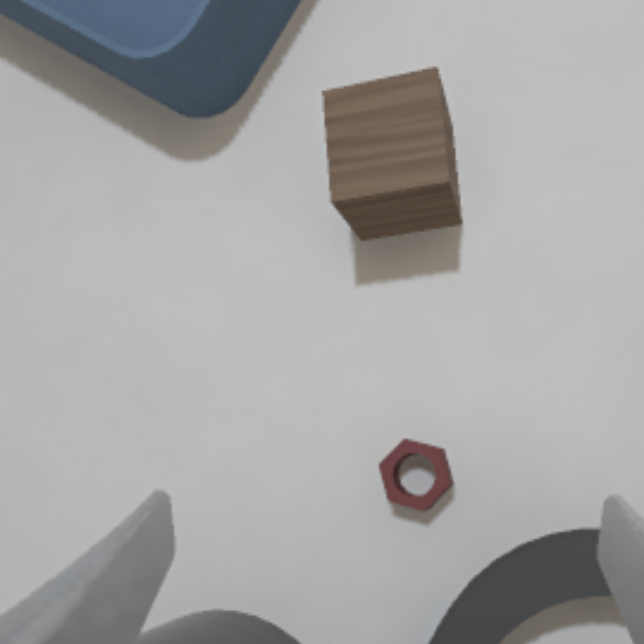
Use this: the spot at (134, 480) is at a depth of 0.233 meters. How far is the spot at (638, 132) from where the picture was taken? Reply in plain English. 0.205 meters.
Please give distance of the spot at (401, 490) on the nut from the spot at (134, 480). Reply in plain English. Straight line: 0.094 meters.
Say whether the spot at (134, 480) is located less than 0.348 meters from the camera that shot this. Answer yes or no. Yes
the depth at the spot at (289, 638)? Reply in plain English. 0.203 meters.
